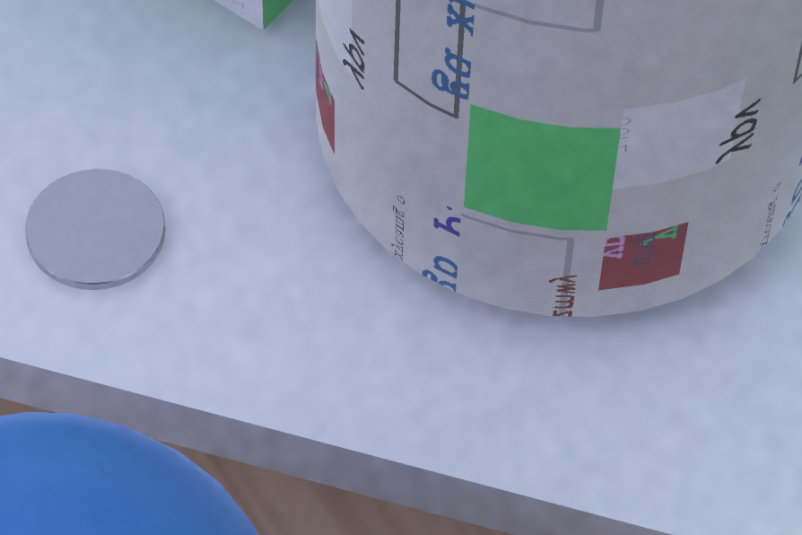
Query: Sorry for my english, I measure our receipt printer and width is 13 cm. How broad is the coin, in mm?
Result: 23 mm
